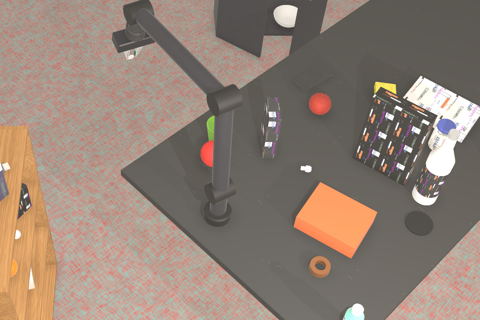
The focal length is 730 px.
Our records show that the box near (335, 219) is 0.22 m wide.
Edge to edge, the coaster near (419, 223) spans 0.1 m.
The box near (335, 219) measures 0.22 m across.
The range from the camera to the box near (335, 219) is 2.41 m.
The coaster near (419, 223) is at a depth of 2.5 m.
